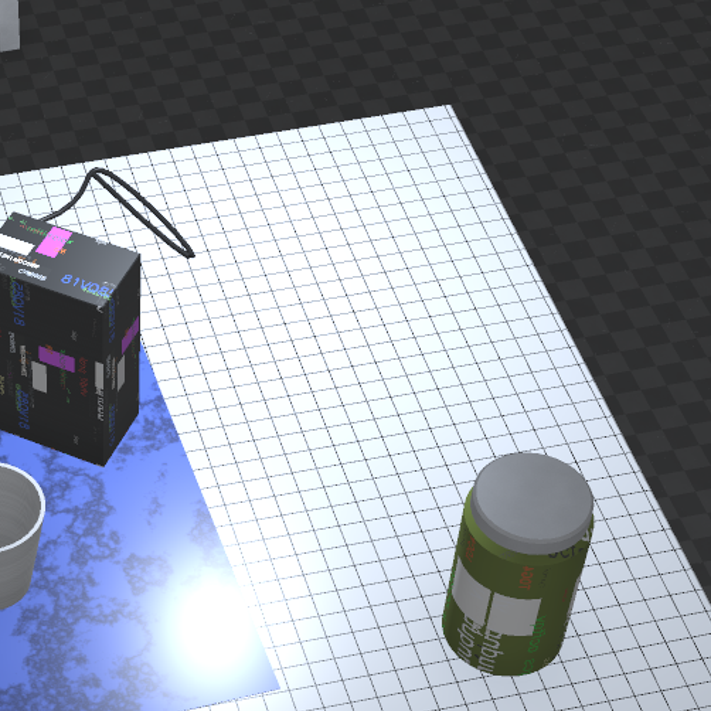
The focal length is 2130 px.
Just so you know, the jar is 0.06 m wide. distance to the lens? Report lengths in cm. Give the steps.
True span = 6.0 cm (from the question)
Opposite edges: (455, 551), (580, 576)
Span in pixels = √((580 − 455)² + (576 − 551)²) = 127 px
Distance from the camera = focal length × true span ÷ span in pixels = 2130 × 6.0 ÷ 127 = 100.6 cm
